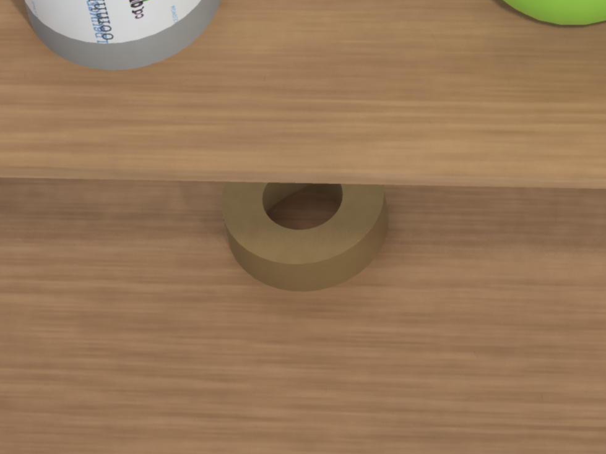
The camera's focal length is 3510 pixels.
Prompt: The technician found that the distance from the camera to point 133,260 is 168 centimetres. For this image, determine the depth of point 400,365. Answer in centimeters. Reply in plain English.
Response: The depth is 162.8 centimetres.

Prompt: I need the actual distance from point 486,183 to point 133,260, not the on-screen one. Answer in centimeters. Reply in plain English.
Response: I get 32.4 centimetres.

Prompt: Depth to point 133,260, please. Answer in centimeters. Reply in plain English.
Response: That's 168 centimetres.

